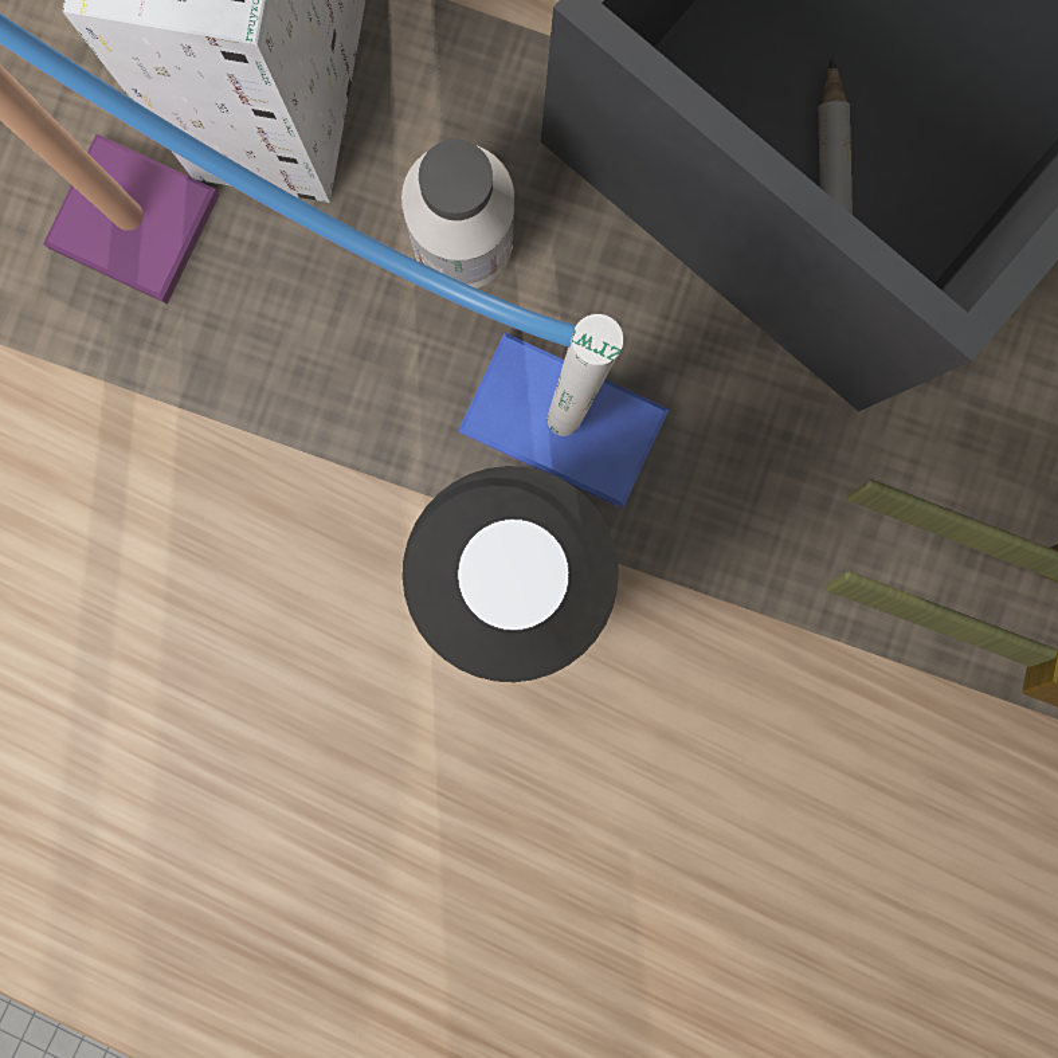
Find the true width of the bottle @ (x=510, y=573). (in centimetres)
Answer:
7 centimeters, roughly.
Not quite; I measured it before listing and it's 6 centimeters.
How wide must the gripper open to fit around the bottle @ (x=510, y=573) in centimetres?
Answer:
It's 6 centimeters.
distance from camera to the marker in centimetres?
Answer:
It's 56 centimeters away.
